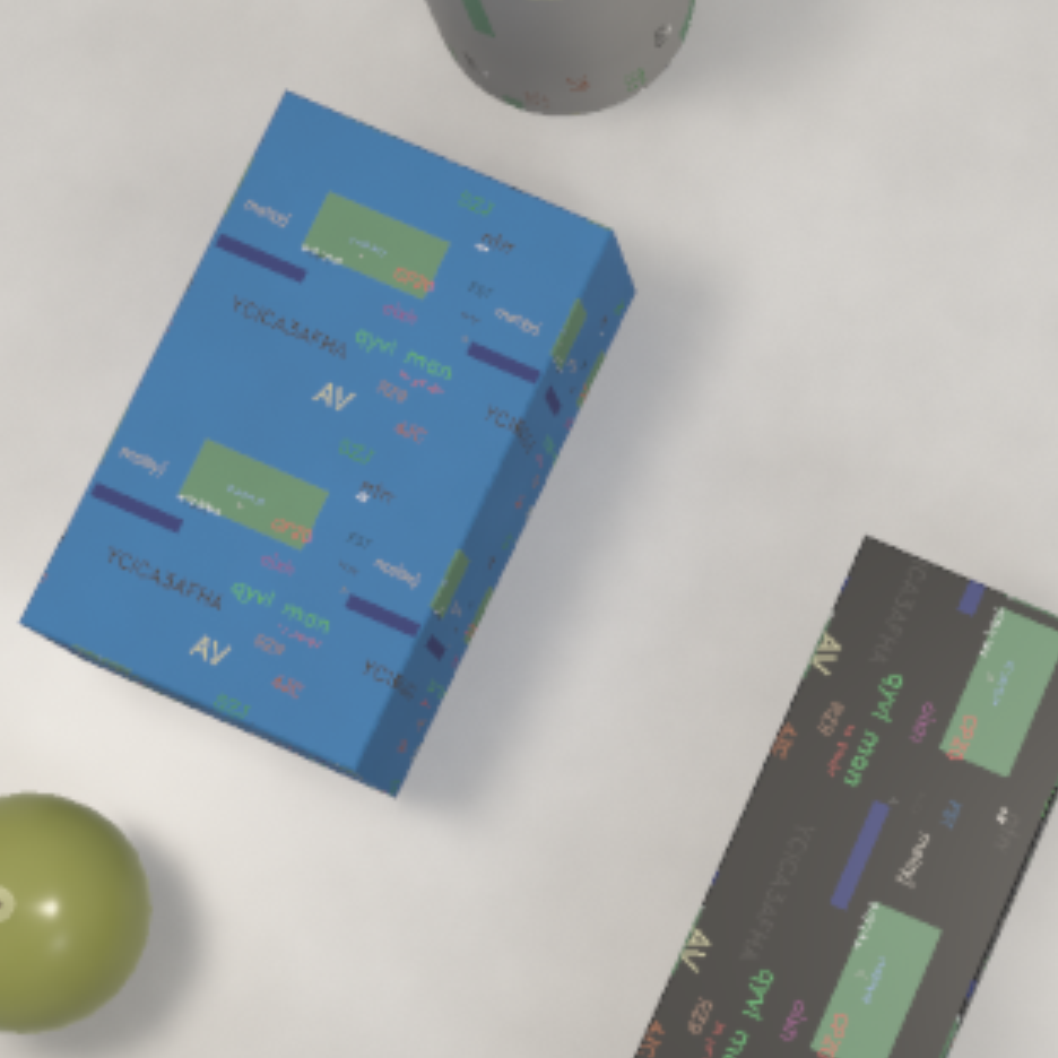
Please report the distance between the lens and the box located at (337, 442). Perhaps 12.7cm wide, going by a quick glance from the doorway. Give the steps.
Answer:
Actual size: about 10.8 cm
Edge pixels: (155, 353), (522, 527)
Apparent size = sqrt((522 - 155)^2 + (527 - 353)^2) = 406 px
Focal length: about 3320 px
Depth = focal length * actual size / apparent size = 3320 * 10.8 / 406 = 88.3 cm
